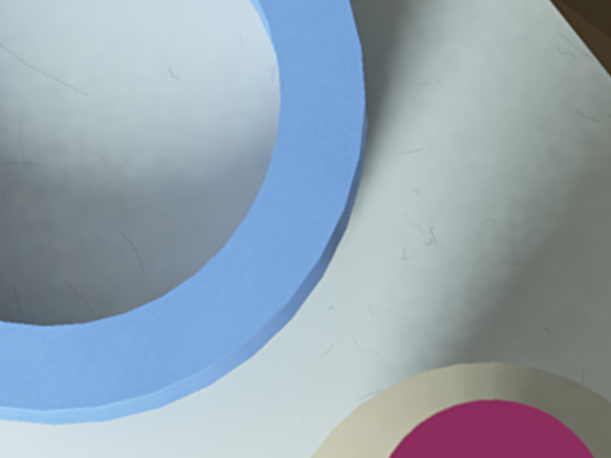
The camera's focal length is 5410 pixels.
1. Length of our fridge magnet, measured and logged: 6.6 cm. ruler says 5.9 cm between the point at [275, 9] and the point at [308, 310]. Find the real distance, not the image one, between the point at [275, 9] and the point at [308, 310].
5.9 cm
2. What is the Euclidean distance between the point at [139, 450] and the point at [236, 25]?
about 8.2 cm
